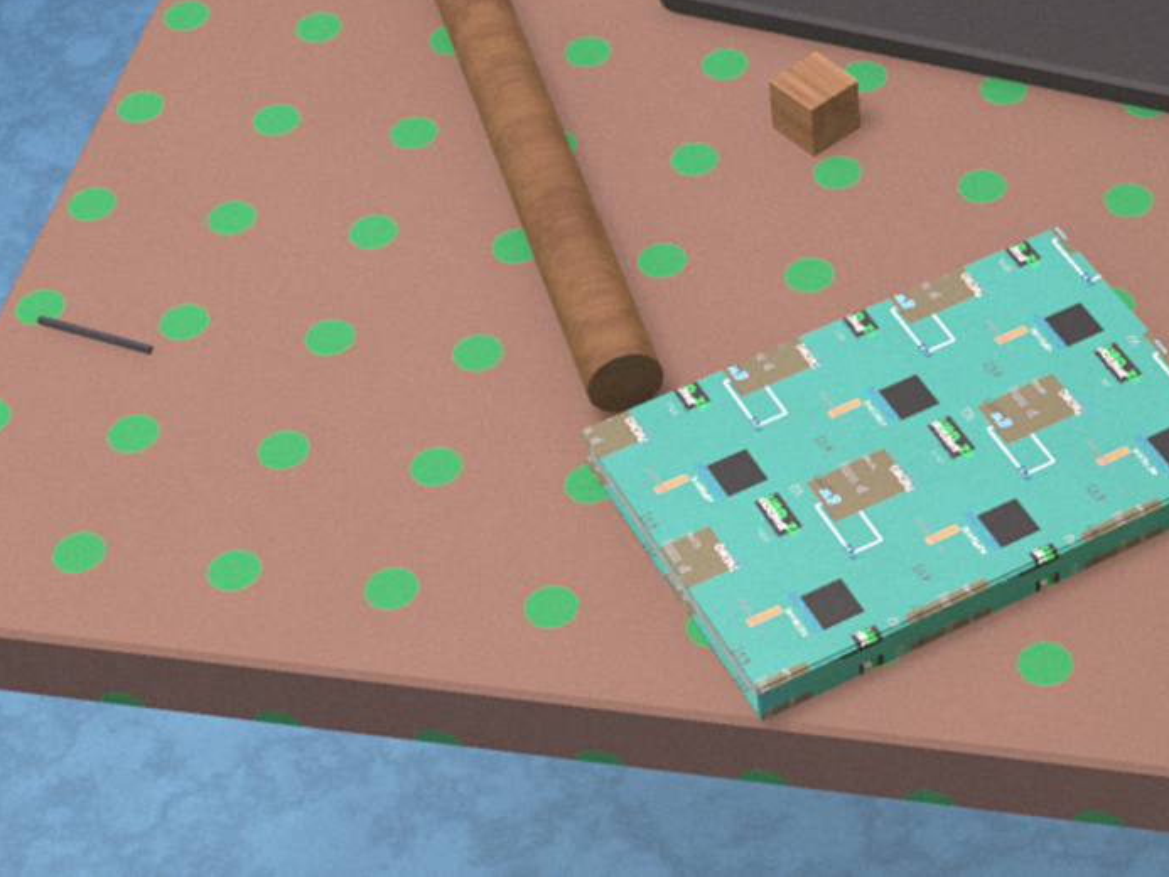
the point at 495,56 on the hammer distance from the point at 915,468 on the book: 22.9 cm
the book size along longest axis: 17.3 cm
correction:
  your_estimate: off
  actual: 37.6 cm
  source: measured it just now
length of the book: 37.6 cm
